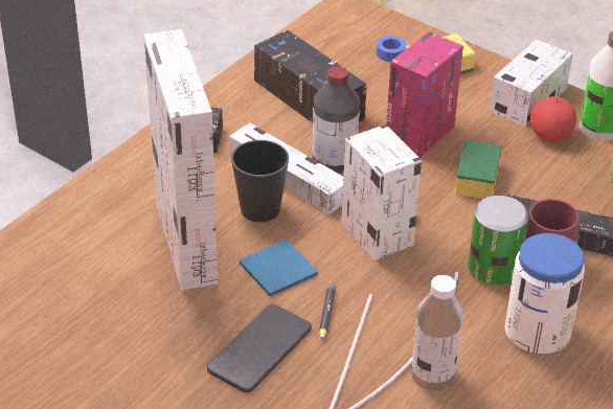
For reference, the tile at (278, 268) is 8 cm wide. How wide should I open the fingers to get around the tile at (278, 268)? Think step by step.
Actual size ≈ 8.0 cm (given)
Answer: 8.0 cm
